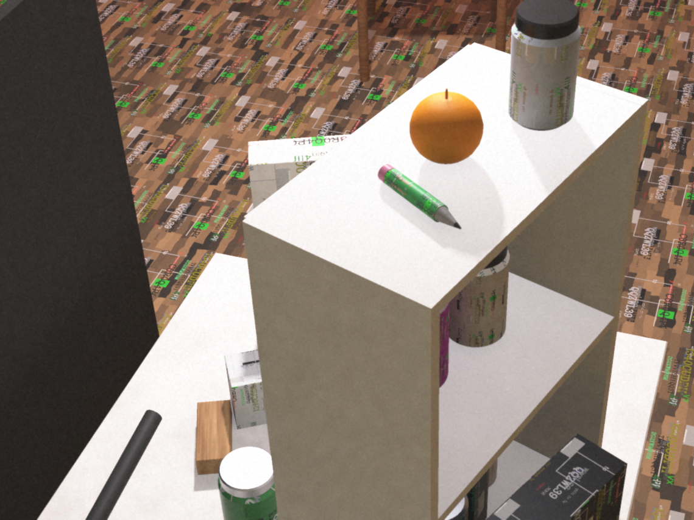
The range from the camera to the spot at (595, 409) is 142.9 centimetres.
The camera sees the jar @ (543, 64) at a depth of 108.3 centimetres.
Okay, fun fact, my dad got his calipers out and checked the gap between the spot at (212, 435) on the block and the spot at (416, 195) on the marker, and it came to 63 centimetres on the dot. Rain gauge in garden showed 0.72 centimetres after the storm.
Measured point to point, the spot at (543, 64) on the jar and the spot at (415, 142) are 13.1 centimetres apart.
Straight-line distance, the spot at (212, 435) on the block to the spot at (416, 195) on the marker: 63 centimetres.
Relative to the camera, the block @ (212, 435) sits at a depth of 155.7 centimetres.
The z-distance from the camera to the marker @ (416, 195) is 103.7 centimetres.
